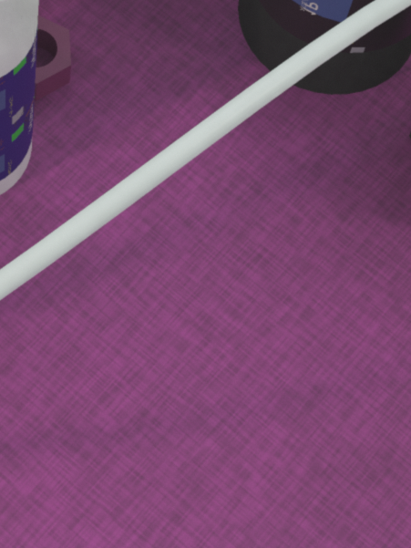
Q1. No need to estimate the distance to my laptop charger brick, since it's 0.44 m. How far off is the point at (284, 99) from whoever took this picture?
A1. About 0.823 m

